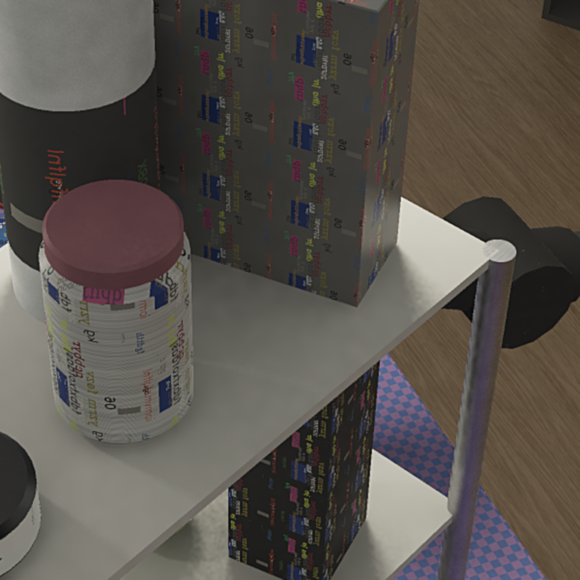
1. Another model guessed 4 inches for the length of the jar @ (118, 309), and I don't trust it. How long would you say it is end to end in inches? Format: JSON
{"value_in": 5}
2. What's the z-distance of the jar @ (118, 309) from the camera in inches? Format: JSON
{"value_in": 32}
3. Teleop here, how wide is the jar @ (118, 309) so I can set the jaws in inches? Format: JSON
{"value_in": 3}
